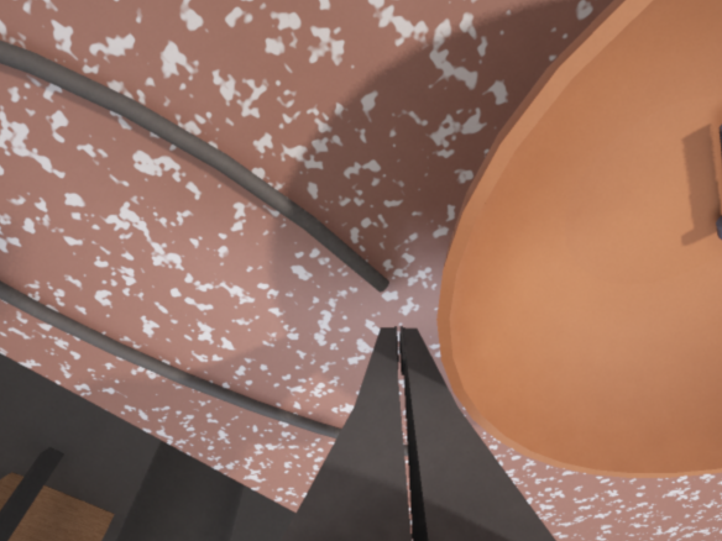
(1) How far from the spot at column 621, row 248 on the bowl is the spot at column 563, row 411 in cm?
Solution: 6 cm.
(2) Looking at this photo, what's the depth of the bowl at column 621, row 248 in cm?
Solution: 13.4 cm.
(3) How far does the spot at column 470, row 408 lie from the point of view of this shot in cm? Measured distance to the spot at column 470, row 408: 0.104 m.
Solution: 10.4 cm.
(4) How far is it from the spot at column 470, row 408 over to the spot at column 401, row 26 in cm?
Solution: 9.6 cm.
